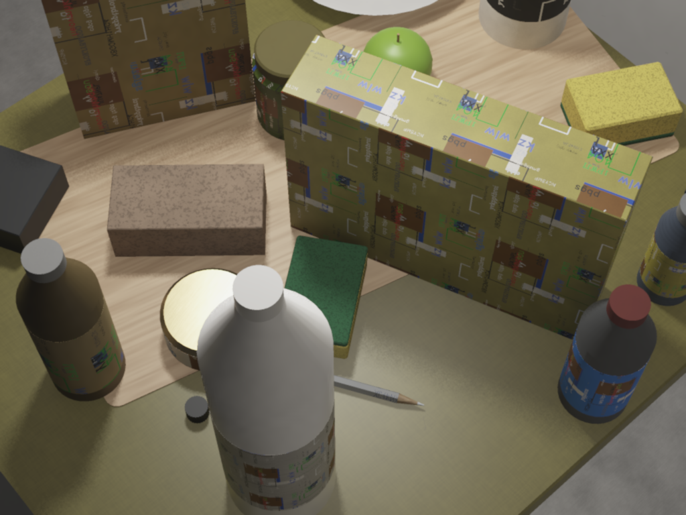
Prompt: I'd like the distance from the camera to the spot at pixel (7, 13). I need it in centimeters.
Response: About 220.1 centimetres

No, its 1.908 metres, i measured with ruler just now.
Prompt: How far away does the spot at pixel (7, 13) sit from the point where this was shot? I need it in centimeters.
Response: 190.8 centimetres

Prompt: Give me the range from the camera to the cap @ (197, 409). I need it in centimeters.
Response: About 87.5 centimetres

